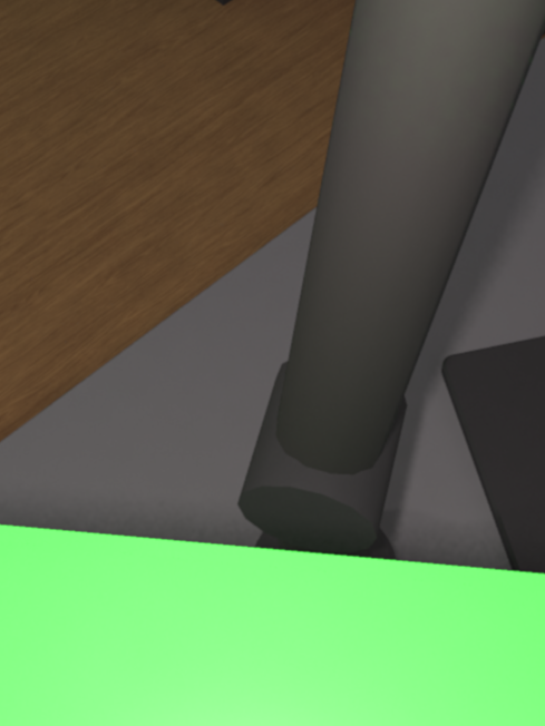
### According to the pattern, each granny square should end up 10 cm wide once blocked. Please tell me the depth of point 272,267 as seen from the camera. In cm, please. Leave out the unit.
80

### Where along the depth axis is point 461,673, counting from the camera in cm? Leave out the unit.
24

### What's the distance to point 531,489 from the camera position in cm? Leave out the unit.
69

